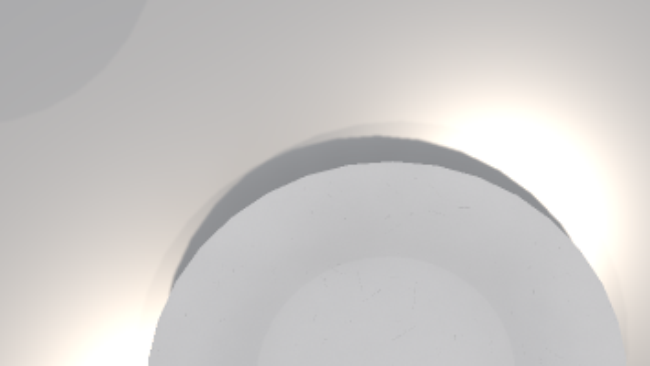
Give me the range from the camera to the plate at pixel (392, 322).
The camera is 0.359 m from the plate at pixel (392, 322).

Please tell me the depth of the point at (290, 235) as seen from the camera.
It's roughly 0.345 m from the lens.

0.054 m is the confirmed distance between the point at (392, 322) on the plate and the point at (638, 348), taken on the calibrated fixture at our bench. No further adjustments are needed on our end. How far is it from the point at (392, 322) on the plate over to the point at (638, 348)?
I get 0.054 m.

